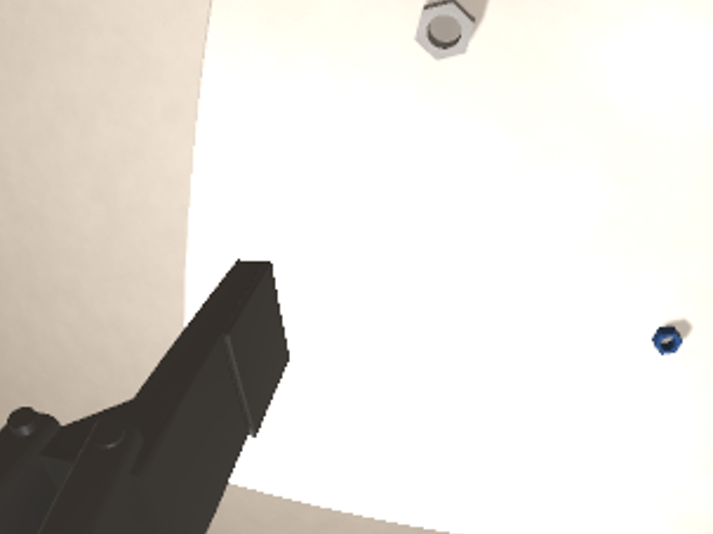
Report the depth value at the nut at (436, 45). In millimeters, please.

316 mm

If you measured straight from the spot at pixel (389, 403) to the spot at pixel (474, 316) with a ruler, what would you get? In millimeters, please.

96 mm

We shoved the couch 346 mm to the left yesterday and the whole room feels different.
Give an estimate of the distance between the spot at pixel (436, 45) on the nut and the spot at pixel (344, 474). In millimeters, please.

334 mm

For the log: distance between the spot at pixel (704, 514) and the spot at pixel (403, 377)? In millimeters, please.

284 mm

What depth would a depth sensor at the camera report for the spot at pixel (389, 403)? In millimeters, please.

465 mm

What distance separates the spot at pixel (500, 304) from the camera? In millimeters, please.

405 mm

